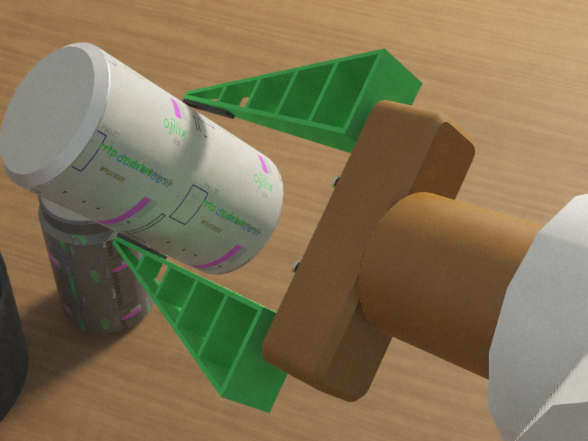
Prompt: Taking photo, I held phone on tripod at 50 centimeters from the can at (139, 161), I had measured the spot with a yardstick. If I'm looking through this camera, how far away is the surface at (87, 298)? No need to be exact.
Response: 94 centimeters from the camera.

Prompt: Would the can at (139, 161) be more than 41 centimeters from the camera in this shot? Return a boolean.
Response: True

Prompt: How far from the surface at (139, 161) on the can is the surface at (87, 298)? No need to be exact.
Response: 47 centimeters

